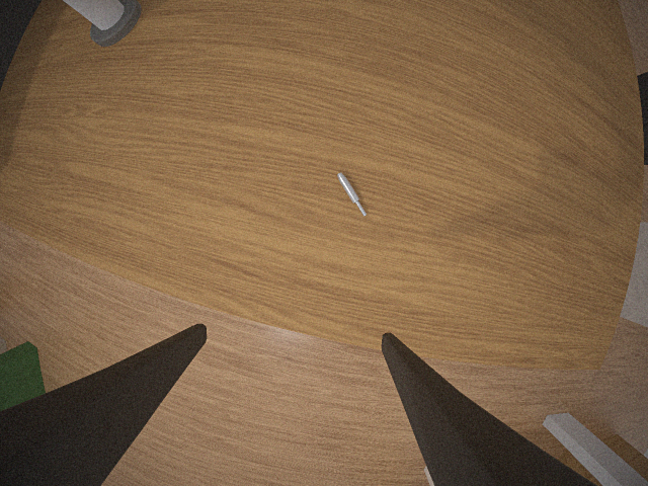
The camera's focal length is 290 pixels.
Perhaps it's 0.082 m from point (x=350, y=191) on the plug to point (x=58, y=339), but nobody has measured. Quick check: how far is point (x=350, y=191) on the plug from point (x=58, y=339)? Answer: 1.733 m
